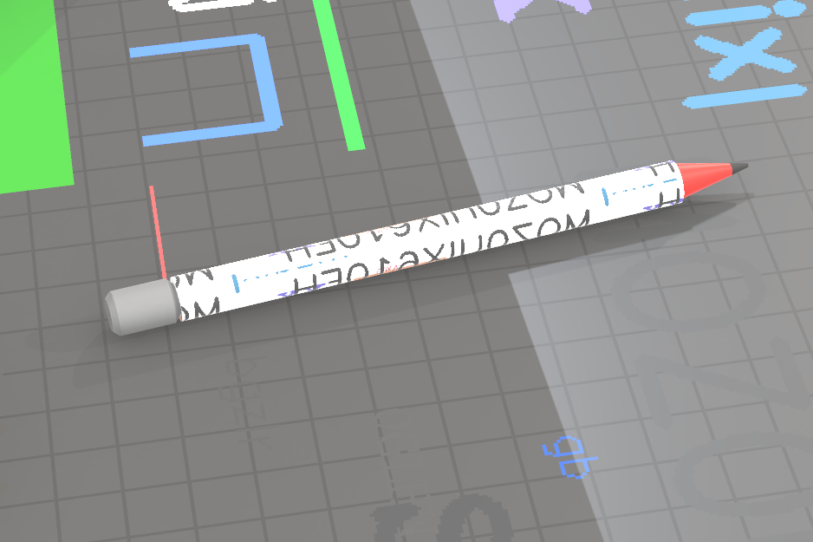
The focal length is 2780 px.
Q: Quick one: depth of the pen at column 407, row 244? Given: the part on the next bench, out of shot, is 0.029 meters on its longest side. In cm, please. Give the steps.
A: True span ≈ 11.1 cm
Edges: (106, 315), (747, 164)
Span in pixels = √((747 - 106)² + (315 - 164)²) = 659 px
Depth = focal length × true span / span in pixels = 2780 × 11.1 / 659 = 46.8 cm
